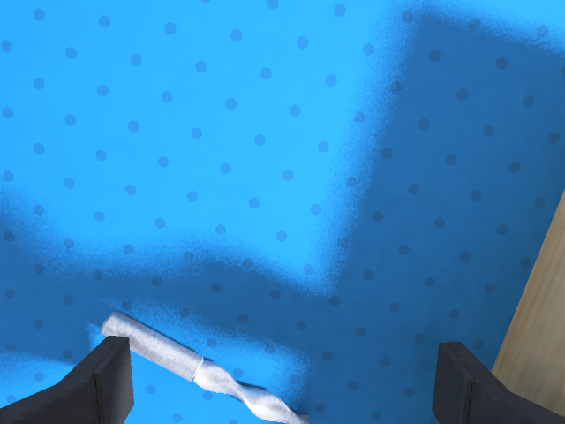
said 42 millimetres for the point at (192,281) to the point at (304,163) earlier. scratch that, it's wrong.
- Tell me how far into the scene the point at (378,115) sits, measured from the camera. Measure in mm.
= 110
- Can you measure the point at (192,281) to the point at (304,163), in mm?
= 52
